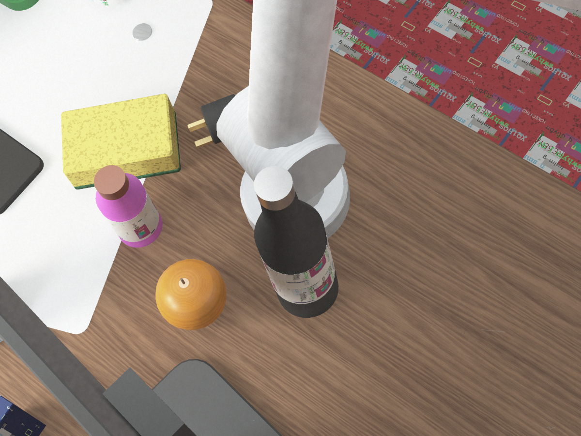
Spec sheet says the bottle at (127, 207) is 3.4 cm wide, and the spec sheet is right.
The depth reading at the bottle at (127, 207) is 71.3 cm.
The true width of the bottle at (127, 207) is 3.4 cm.
